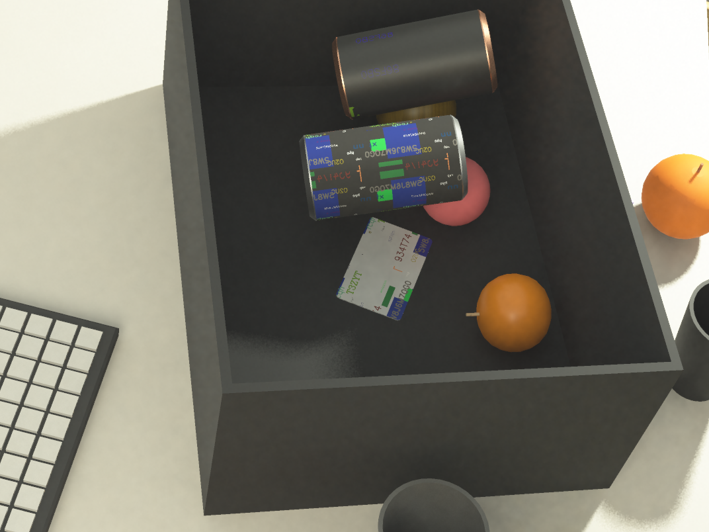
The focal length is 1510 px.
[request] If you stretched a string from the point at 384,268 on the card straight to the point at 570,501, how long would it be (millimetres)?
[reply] about 235 mm
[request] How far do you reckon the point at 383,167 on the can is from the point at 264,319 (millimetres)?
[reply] about 148 mm
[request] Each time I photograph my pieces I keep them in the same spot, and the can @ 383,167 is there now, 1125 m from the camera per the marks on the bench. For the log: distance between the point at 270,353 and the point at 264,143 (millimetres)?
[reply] about 204 mm
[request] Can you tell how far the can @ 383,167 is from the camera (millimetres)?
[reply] I think there's been a mix-up: it looks like 1125 mm, not 1125 m.
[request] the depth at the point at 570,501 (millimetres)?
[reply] about 1103 mm
